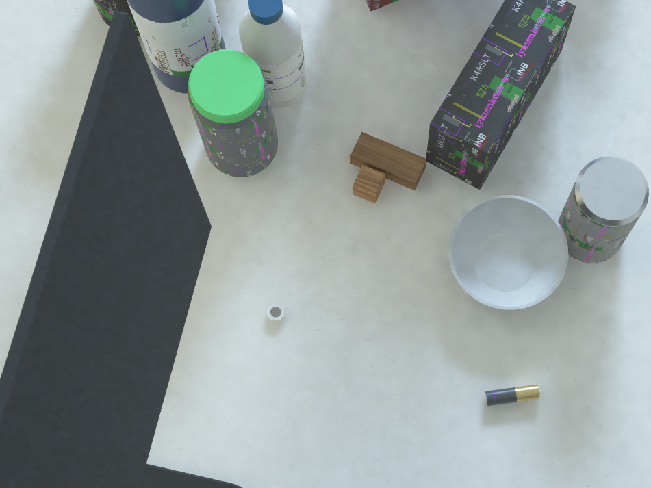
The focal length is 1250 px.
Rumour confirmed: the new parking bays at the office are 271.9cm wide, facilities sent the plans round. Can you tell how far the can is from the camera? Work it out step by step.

True size ≈ 6.3 cm
Opposite edges: (570, 192), (632, 227)
Size in the image = √((632 − 570)² + (227 − 192)²) = 71 px
Distance = focal length × true size ÷ size in the image = 1250 × 6.3 ÷ 71 = 110.9 cm
